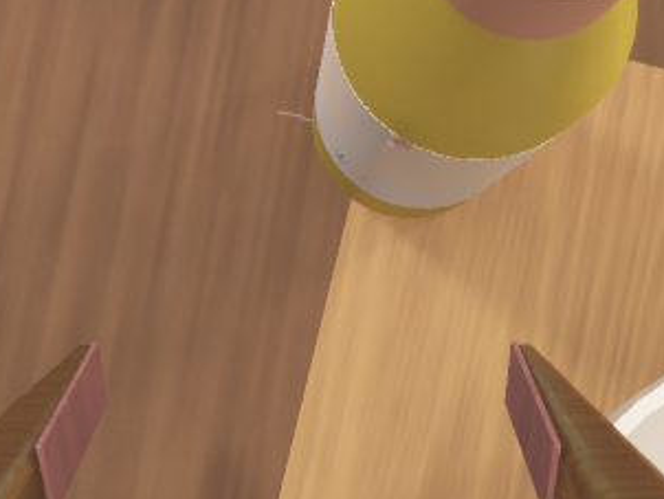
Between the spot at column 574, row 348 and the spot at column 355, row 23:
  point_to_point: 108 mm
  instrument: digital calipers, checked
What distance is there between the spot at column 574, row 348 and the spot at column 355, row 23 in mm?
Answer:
108 mm
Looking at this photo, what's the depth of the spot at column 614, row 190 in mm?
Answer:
194 mm
